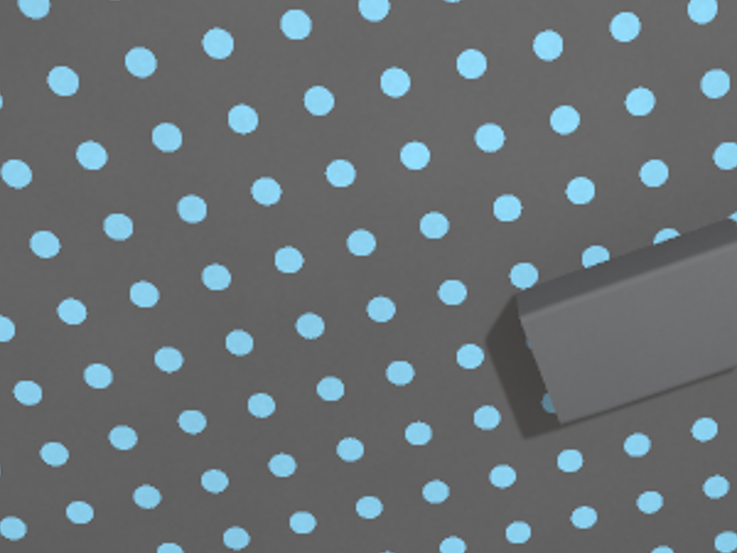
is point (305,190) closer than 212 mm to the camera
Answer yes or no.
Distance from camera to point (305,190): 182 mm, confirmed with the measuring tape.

Yes

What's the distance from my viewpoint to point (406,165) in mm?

180 mm

